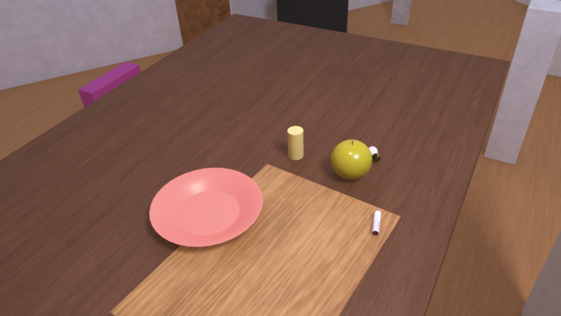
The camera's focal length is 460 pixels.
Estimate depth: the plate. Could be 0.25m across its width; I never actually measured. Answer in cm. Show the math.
True size ≈ 17.9 cm
Edge pixels: (150, 219), (261, 194)
Size in pixels = √((261 − 150)² + (219 − 194)²) = 114 px
Distance from the camera = focal length × true size / size in pixels = 460 × 17.9 / 114 = 72.2 cm
